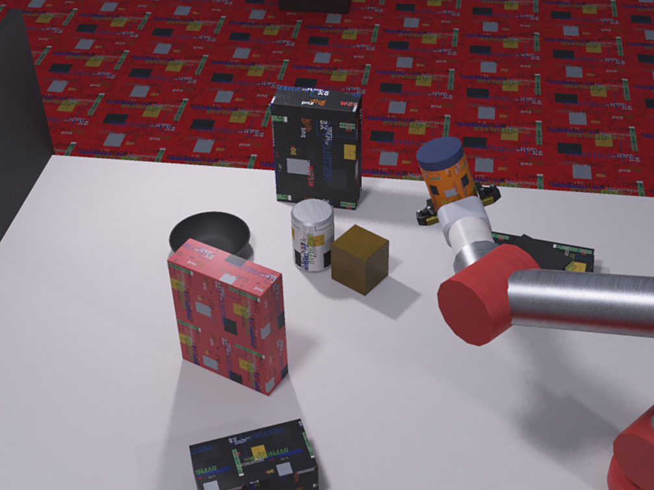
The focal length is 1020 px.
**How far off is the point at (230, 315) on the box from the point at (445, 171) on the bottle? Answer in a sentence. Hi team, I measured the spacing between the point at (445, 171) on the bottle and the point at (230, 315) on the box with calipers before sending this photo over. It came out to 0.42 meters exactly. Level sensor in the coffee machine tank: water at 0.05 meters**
The Euclidean distance from the point at (445, 171) on the bottle to the point at (230, 315) on the box measures 0.42 meters.

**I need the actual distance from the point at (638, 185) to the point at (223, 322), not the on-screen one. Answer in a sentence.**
The distance from the point at (638, 185) to the point at (223, 322) is 2.26 meters.

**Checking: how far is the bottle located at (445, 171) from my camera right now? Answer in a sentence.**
The distance between the lens and the bottle located at (445, 171) is 1.58 meters.

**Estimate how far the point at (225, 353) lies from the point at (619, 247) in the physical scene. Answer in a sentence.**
Measured in 3D, the distance from the point at (619, 247) to the point at (225, 353) is 0.83 meters.

